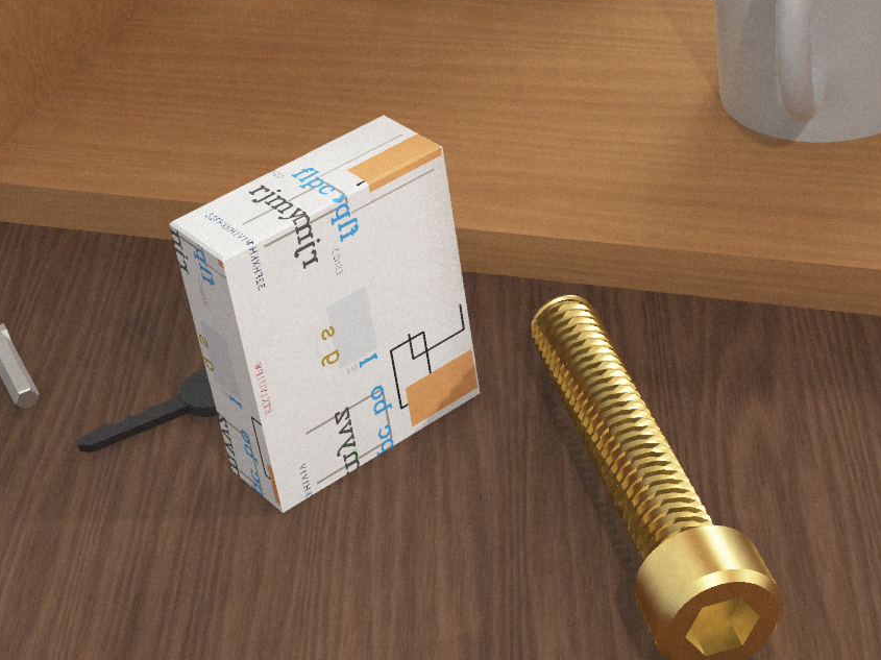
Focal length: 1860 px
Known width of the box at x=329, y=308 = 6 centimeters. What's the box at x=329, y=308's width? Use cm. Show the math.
Actual size = 6.0 cm (as stated)
So the width is 6.0 cm.
